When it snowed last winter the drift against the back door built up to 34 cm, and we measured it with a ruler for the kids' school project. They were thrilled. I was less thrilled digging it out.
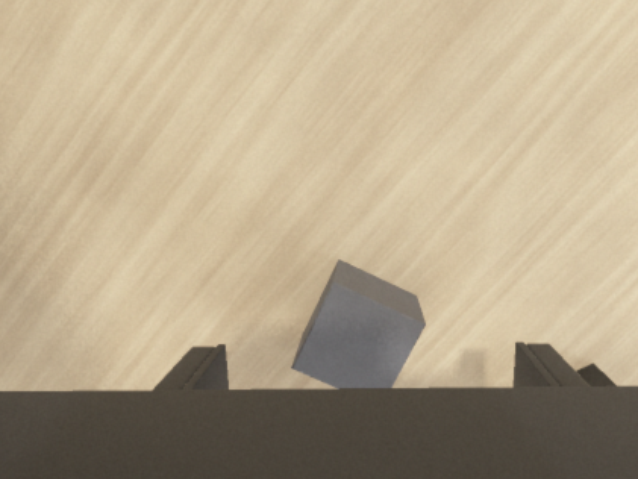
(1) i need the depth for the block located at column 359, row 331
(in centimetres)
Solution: 14
